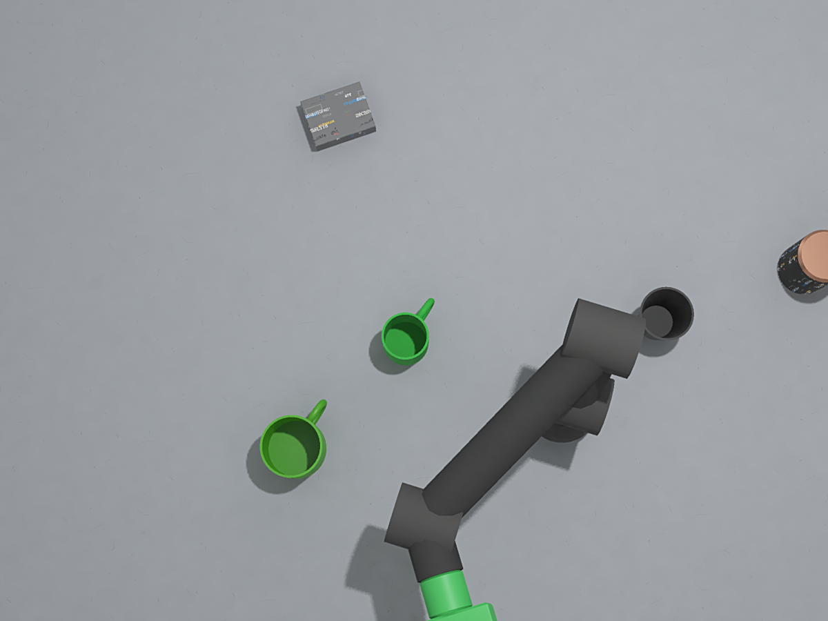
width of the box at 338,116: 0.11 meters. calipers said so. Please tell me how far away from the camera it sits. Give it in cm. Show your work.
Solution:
True span ~ 11.0 cm (your figure)
Endpoints: (308, 126), (367, 106)
Apparent span = sqrt((367 - 308)**2 + (126 - 106)**2) = 62 px
Focal length ~ 1290 px
Distance = focal length * true span / apparent span = 1290 * 11.0 / 62 = 228.9 cm
